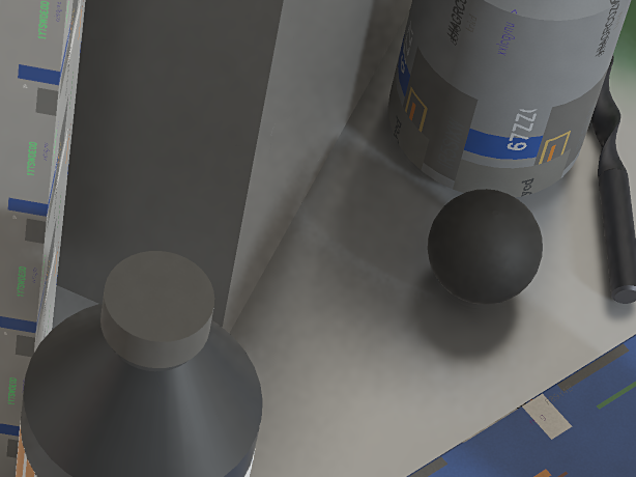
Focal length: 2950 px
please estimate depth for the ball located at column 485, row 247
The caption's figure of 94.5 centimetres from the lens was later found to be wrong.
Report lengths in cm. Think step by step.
Real span ≈ 3.9 cm
Endpoints: (428, 246), (542, 246)
Span in the image = 542 - 428 = 114 px
Distance from the camera = focal length × real span / span in the image = 2950 × 3.9 / 114 = 100.9 cm
